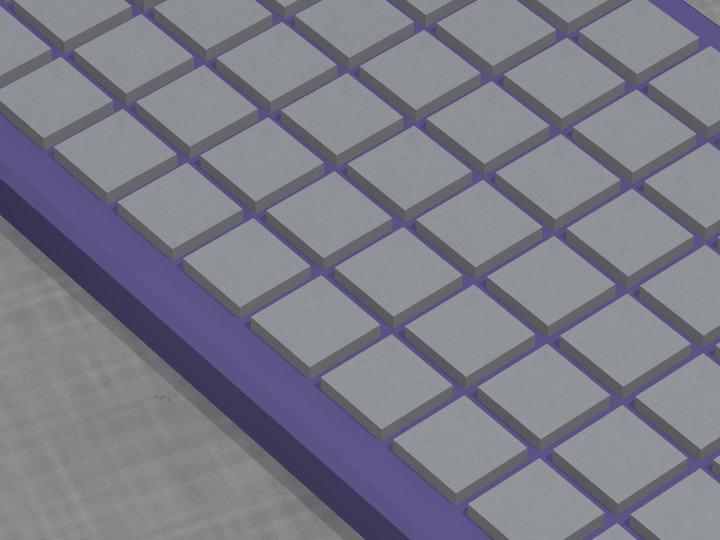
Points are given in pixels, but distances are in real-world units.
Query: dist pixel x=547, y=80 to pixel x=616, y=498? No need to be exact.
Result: around 4 in
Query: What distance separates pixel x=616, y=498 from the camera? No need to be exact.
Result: around 24 in
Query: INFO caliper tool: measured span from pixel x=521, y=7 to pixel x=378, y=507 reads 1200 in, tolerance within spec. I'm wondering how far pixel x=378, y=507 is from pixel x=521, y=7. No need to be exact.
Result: I think there's been a mix-up: it looks like 5 in, not 1200 in.
